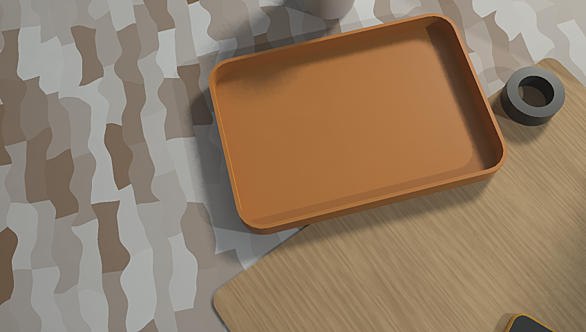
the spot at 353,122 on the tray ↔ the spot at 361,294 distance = 15 cm
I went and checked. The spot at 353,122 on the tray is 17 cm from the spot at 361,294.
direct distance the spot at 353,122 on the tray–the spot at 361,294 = 17 cm
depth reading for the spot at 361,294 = 52 cm
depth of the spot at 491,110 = 56 cm
